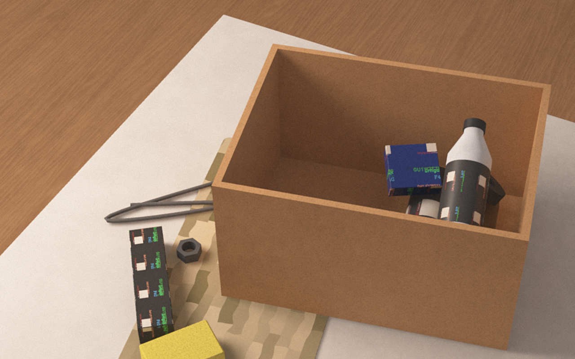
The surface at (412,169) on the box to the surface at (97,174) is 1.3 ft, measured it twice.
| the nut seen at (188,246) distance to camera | 4.3 ft |
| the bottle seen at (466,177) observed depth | 3.8 ft |
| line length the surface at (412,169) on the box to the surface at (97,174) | 1.3 ft |
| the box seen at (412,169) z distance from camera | 4.2 ft |
